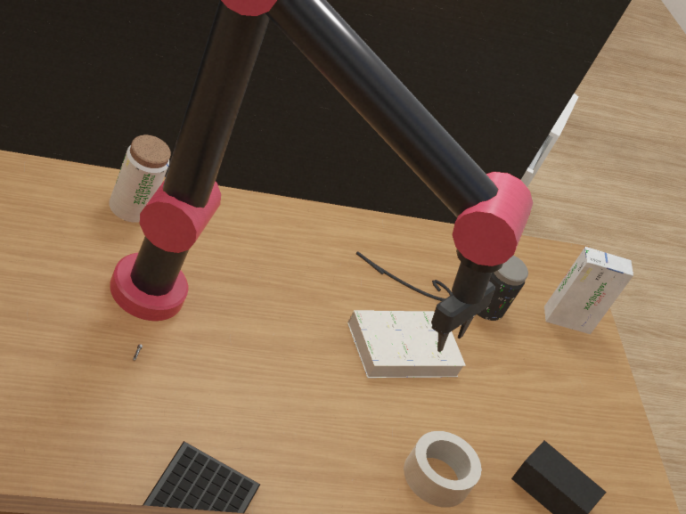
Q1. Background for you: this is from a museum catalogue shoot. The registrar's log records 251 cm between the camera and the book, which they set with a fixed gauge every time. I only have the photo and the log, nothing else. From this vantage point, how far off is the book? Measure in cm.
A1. 251 cm.

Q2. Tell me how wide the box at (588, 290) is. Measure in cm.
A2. 10 cm.

